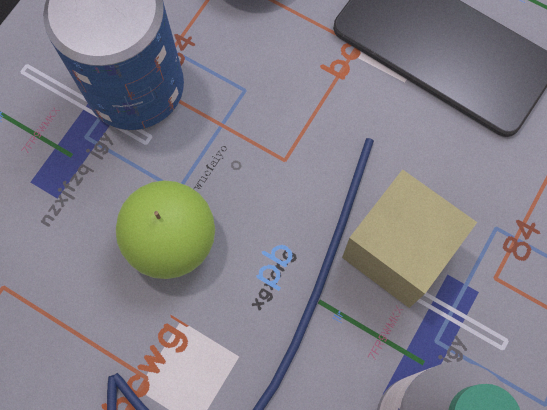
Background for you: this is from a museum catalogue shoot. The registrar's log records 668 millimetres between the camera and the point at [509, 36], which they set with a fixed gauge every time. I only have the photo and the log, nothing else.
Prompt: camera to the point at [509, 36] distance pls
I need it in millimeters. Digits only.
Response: 668

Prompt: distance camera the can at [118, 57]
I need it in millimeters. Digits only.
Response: 532

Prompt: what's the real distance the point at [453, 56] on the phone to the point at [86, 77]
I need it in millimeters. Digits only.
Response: 324

